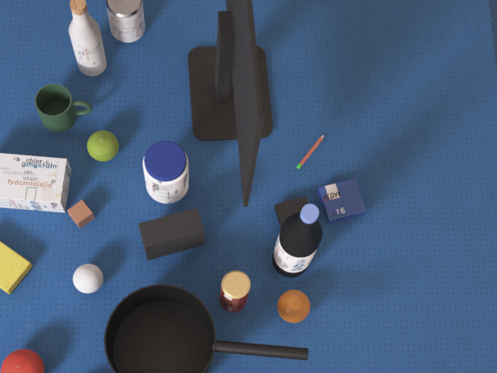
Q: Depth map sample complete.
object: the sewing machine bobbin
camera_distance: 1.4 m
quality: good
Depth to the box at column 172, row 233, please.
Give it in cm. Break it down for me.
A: Physical span: about 11.7 cm
Edges: (142, 242), (202, 225)
Span in pixels = sqrt((202 - 142)^2 + (242 - 225)^2) = 62 px
Focal length: about 820 px
Distance from the camera = focal length * physical span / span in pixels = 820 * 11.7 / 62 = 154.7 cm
